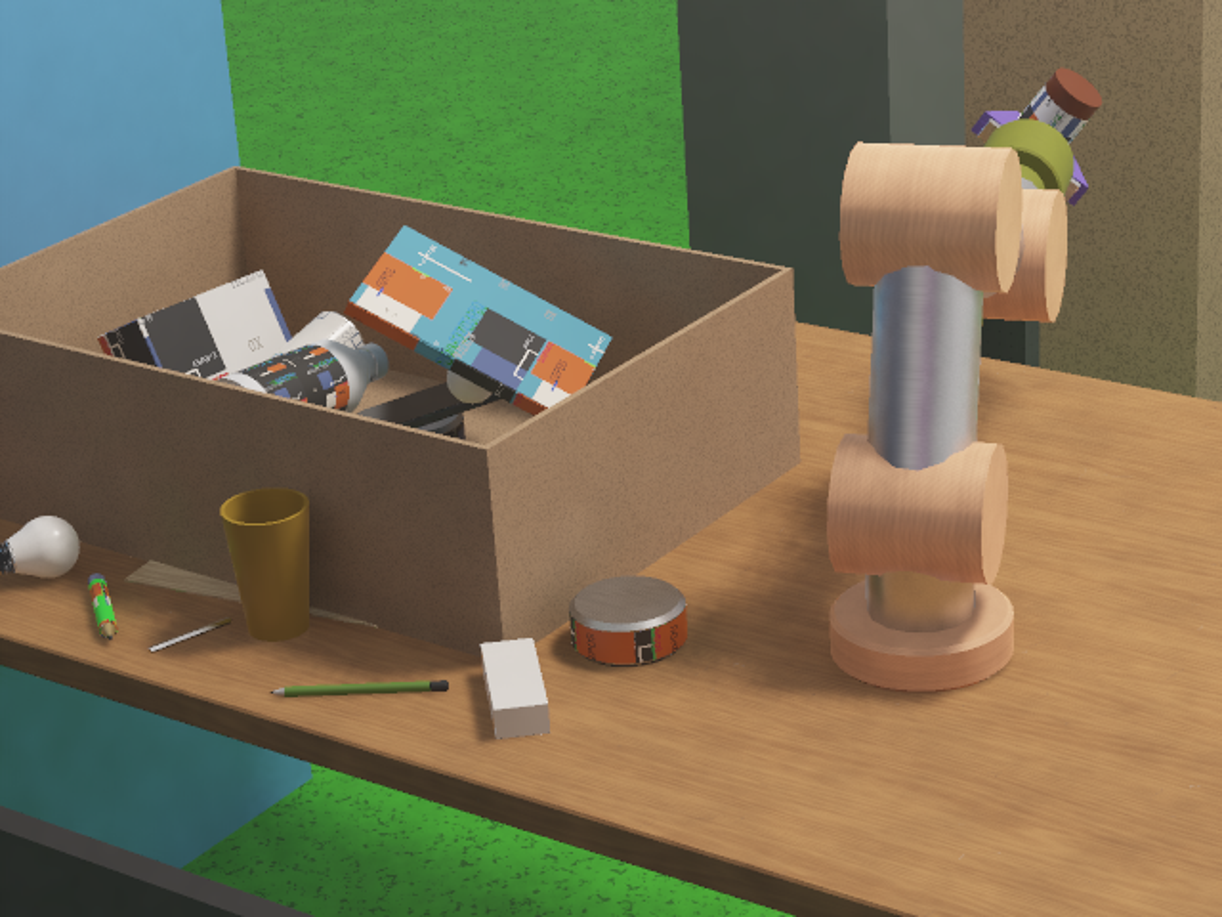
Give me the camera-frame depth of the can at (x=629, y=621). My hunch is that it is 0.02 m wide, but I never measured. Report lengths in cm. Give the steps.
Actual size ~ 8.4 cm
Edges: (569, 620), (686, 620)
Size in the image = 686 - 569 = 117 px
Focal length ~ 2990 px
Depth = focal length * actual size / size in the image = 2990 * 8.4 / 117 = 214.7 cm
